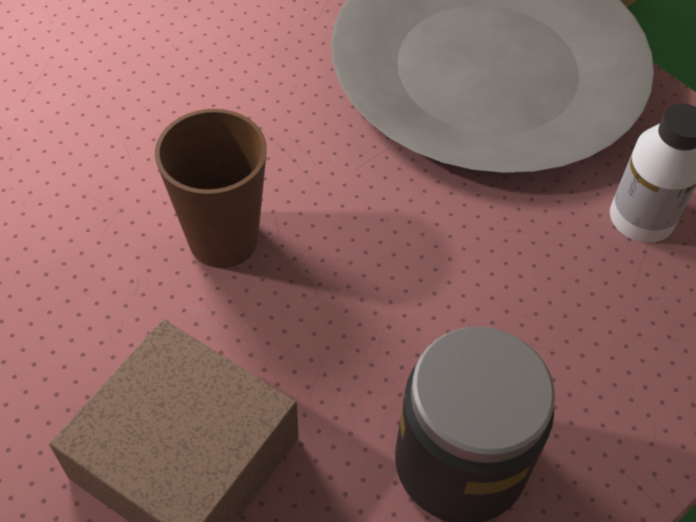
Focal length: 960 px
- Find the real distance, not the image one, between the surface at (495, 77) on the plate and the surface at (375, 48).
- Around 0.102 metres.
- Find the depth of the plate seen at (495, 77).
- I'd say 0.789 metres.
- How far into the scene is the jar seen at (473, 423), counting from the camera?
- Looks like 0.503 metres.
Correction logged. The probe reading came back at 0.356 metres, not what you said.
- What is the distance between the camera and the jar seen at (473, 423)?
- The camera is 0.356 metres from the jar seen at (473, 423).
